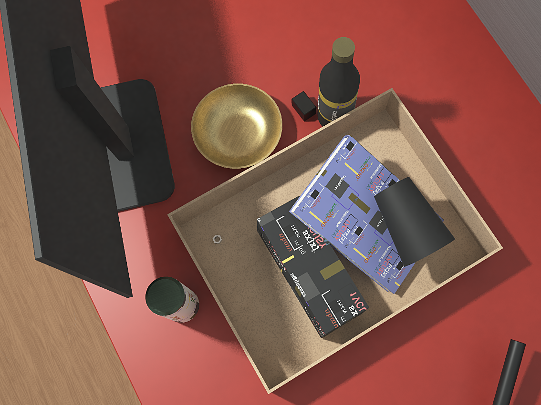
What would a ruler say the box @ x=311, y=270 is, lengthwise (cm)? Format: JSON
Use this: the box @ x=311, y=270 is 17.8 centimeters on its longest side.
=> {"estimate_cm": 17.8}
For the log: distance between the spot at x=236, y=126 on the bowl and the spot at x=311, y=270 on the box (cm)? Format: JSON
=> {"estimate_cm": 26.3}
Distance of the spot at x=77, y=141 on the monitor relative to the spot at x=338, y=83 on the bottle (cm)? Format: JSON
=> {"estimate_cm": 32.8}
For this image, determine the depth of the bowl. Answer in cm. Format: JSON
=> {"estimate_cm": 95.1}
